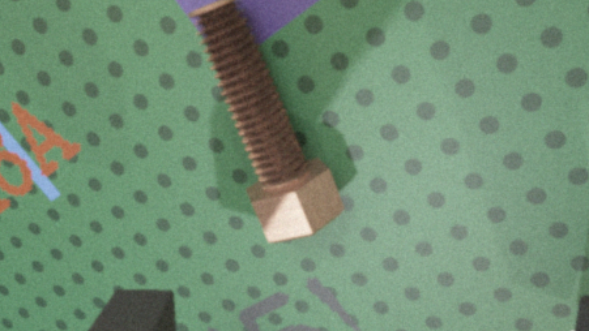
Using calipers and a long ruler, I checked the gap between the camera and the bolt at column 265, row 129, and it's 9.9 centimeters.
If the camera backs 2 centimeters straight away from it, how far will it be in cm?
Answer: 11.9 centimeters.
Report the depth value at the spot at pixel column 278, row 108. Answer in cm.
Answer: Around 9.9 centimeters.
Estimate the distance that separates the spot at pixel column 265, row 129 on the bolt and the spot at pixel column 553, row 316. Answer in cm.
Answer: Around 5.8 centimeters.
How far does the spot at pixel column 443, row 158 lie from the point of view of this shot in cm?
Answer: Around 10.3 centimeters.
